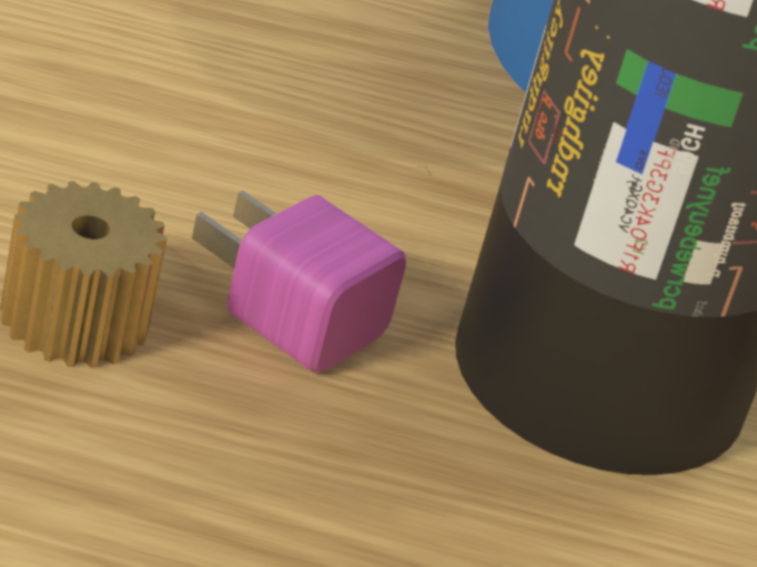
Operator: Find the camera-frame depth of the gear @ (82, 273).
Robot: About 46.8 centimeters.
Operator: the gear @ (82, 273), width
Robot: About 2.9 centimeters.
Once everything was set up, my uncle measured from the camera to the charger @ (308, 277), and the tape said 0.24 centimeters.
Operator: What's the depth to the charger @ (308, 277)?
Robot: 0.24 centimeters can't be right. It looks like about 48 centimeters.
